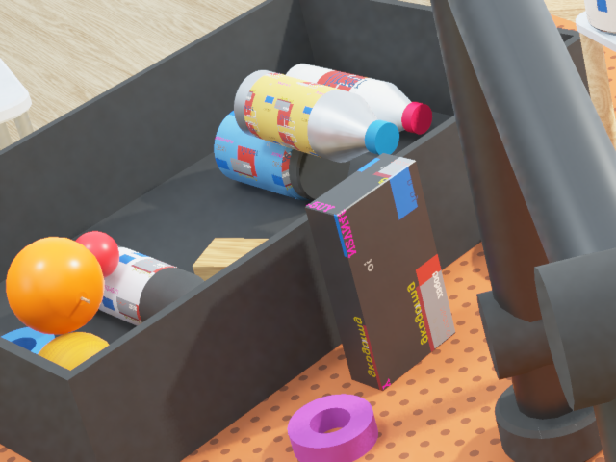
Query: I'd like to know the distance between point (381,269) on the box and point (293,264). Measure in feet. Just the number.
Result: 0.3
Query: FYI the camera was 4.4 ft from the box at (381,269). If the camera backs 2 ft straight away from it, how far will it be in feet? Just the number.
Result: 6.4
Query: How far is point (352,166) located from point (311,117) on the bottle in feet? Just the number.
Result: 0.6
